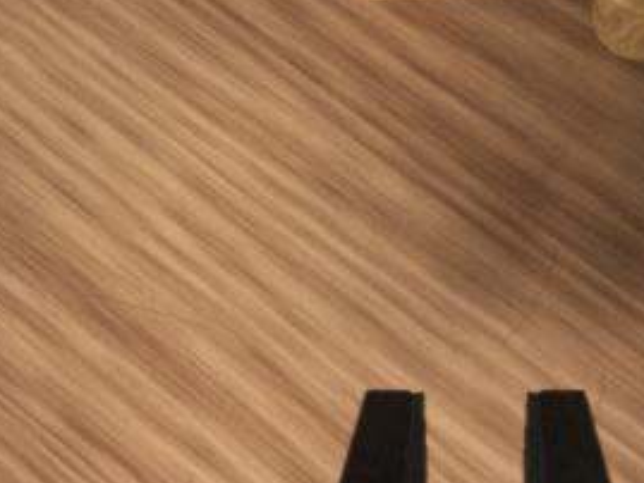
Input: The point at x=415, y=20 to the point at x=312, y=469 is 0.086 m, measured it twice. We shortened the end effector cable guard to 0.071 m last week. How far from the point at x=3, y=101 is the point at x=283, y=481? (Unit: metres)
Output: 0.095
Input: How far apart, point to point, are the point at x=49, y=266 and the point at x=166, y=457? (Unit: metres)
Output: 0.044
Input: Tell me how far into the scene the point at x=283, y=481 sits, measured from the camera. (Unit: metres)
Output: 0.143
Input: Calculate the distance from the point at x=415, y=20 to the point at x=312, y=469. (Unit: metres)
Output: 0.086
